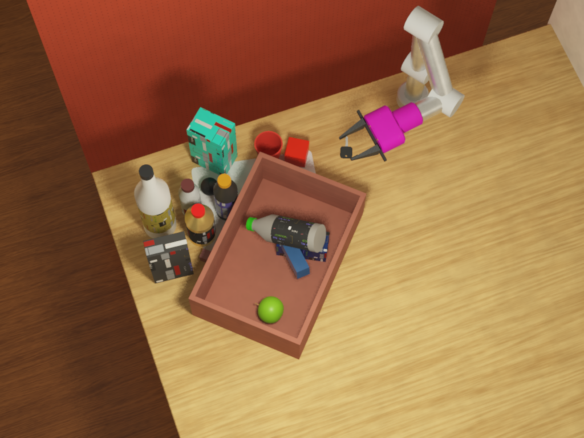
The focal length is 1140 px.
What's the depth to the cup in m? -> Approximately 2.7 meters.
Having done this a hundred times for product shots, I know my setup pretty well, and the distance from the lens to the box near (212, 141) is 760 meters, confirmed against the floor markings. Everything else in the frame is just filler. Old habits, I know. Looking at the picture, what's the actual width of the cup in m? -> Approximately 0.07 meters.
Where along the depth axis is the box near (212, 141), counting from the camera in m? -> 760 meters can't be right. It looks like about 2.54 meters.
